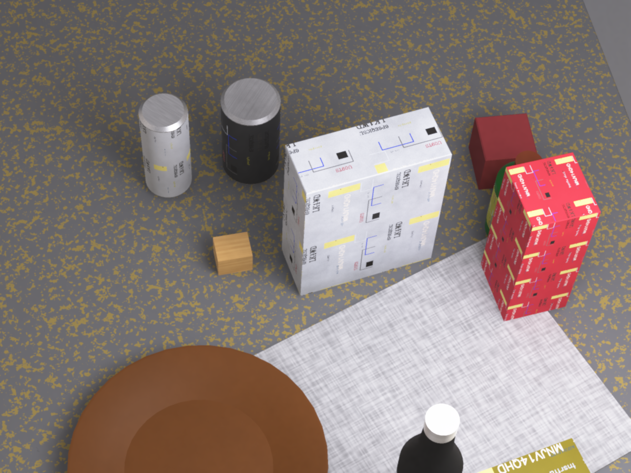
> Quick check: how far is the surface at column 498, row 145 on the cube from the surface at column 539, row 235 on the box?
They're about 0.7 feet apart.
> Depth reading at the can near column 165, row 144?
Roughly 5.1 feet.
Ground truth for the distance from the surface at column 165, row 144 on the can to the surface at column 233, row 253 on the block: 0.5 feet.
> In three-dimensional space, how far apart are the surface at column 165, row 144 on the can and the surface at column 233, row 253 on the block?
It's 0.5 feet, as stated.
